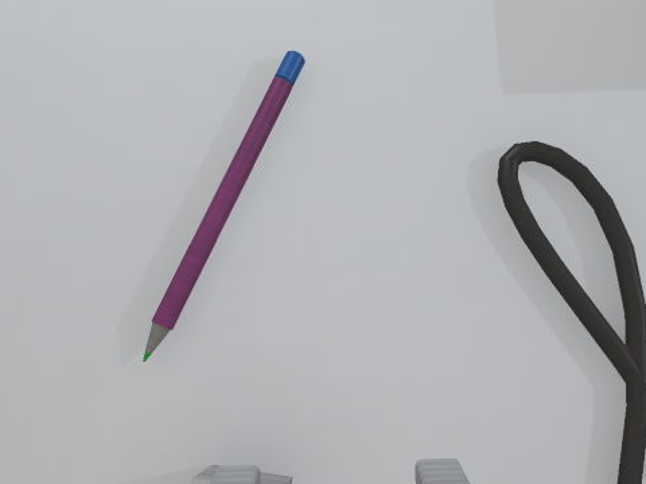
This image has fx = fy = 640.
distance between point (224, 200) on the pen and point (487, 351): 97 millimetres
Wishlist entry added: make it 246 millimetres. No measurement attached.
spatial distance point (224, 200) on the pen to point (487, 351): 97 millimetres
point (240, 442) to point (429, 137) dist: 116 millimetres
